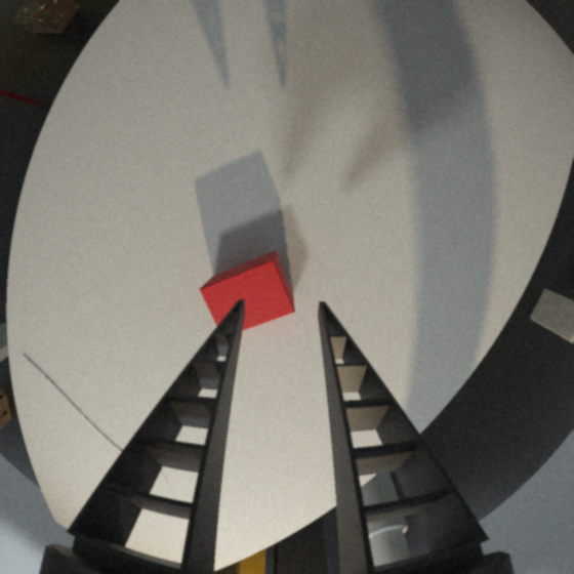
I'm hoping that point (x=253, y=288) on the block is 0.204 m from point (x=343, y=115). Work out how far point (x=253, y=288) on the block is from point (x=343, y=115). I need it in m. 0.157
